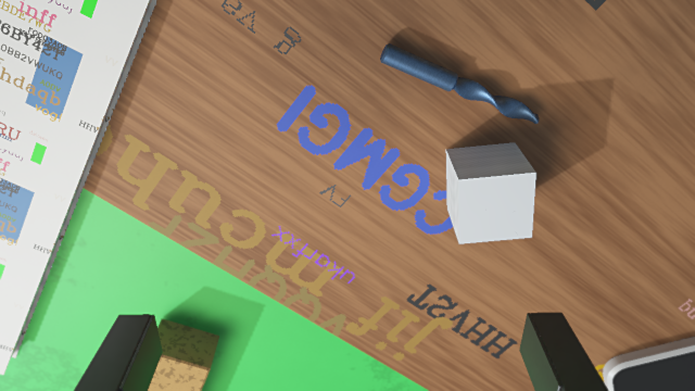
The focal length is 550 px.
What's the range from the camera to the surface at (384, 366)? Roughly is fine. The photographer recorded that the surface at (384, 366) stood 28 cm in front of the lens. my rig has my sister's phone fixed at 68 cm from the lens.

28 cm.

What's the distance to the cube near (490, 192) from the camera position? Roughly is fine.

20 cm.

